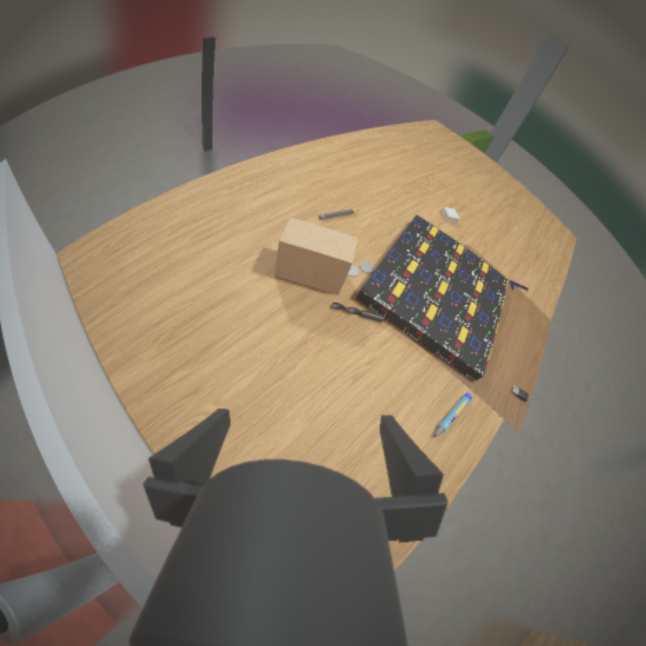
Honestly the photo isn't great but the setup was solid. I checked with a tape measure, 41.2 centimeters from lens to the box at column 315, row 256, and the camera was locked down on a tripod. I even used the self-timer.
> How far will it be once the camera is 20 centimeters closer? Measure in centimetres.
21.2 centimeters
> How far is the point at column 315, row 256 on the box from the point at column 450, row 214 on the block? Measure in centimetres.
about 39.9 centimeters
